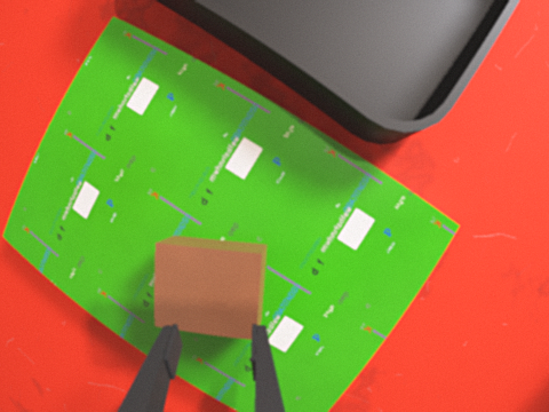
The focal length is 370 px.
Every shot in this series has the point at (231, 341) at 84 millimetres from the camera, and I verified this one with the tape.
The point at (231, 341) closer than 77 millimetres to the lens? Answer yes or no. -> no
